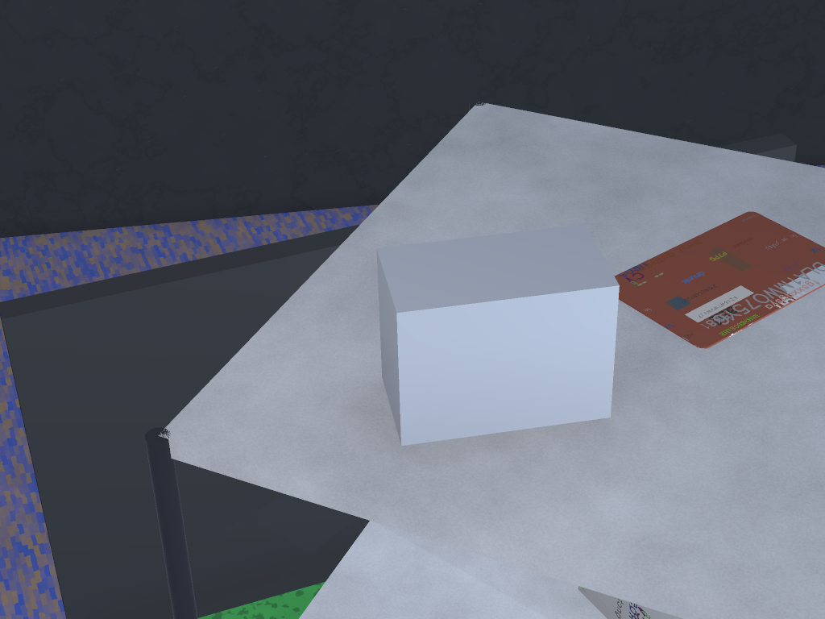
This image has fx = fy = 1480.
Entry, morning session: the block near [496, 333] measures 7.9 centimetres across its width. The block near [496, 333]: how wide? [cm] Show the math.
Physical span ≈ 7.9 cm, as given
Answer: 7.9 cm
